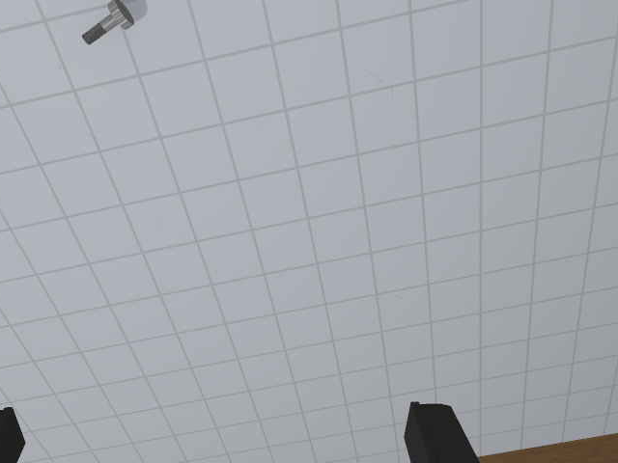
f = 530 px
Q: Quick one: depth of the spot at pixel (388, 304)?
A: ~517 millimetres
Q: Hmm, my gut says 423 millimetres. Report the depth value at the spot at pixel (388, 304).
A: ~517 millimetres
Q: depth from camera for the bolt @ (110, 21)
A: ~341 millimetres
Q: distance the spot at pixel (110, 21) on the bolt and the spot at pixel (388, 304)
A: ~344 millimetres
